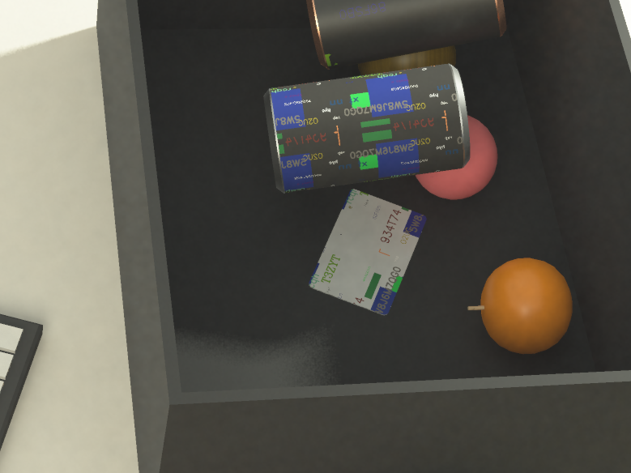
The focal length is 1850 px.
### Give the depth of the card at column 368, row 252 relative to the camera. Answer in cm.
Somewhere near 119.4 centimetres.

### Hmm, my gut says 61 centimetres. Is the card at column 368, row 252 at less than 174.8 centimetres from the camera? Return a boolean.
true

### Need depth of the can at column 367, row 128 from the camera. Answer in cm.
Roughly 112.5 centimetres.

